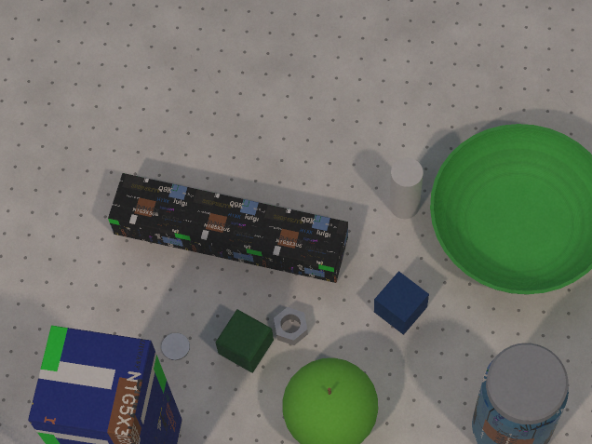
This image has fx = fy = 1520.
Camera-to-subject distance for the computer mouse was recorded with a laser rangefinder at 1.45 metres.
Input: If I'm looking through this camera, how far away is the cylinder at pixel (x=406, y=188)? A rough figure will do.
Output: The camera is 1.24 metres from the cylinder at pixel (x=406, y=188).
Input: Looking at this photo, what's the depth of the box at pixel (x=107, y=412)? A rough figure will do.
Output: Somewhere near 1.03 metres.
